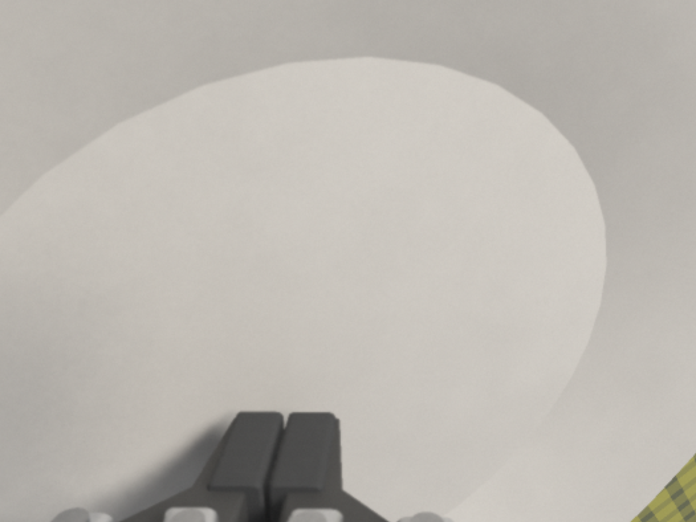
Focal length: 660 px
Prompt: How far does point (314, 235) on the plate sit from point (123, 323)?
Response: approximately 3.1cm

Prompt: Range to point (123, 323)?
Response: approximately 10cm

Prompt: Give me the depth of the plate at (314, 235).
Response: approximately 10.4cm

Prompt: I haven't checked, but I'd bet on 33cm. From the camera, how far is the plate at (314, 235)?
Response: approximately 10.4cm

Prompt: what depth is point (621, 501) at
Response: approximately 17.8cm

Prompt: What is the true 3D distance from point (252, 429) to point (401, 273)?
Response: approximately 3.6cm

